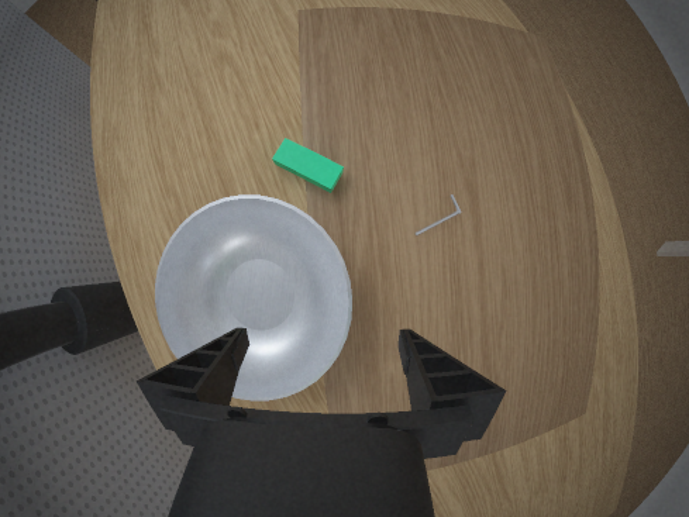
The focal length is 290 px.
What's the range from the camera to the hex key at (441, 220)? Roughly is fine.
0.28 m
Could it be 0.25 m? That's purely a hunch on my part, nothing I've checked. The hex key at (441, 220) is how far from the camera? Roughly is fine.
0.28 m
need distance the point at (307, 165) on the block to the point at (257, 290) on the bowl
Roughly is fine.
0.13 m
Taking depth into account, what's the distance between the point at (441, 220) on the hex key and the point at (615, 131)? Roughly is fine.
2.11 m
